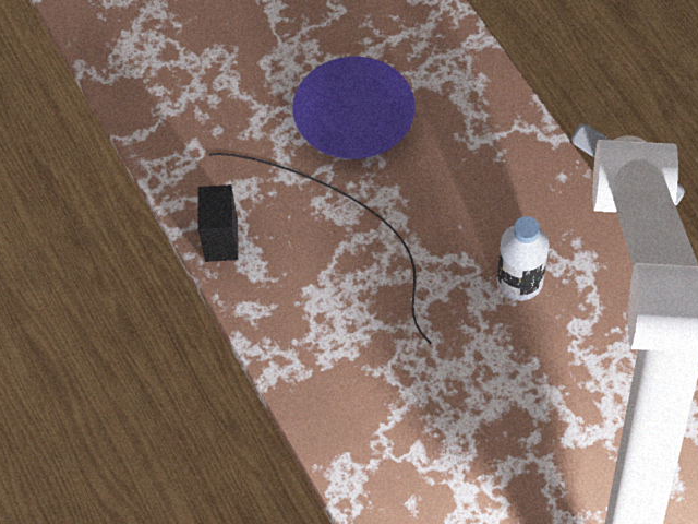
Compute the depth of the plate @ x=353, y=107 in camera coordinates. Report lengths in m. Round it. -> 2.2
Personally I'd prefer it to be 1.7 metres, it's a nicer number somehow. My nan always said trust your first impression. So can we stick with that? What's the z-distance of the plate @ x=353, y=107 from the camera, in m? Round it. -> 2.2
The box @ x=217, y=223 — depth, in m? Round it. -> 2
